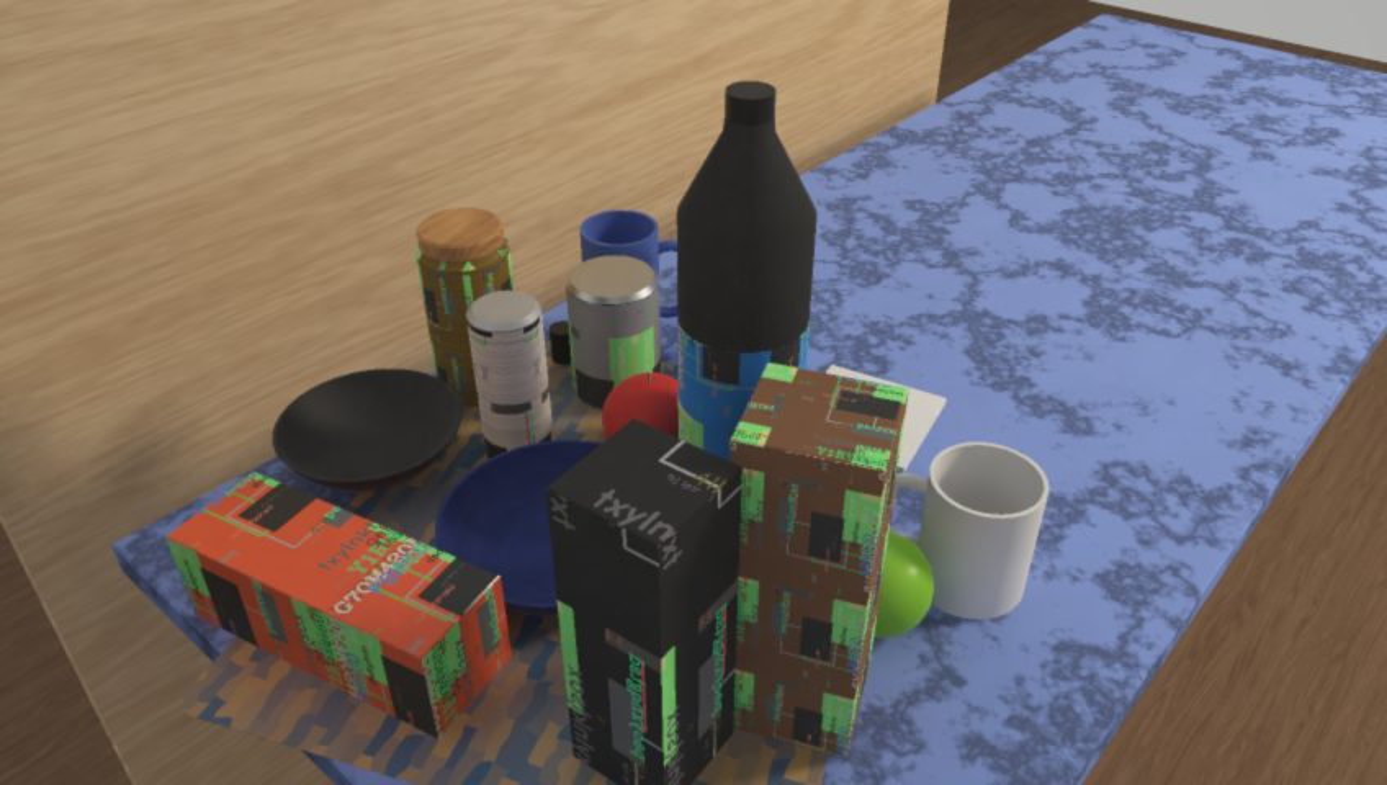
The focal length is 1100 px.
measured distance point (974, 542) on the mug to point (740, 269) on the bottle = 22.4 centimetres
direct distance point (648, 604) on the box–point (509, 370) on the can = 31.6 centimetres
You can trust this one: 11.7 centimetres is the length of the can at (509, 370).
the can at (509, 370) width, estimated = 4.9 centimetres
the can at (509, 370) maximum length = 11.7 centimetres
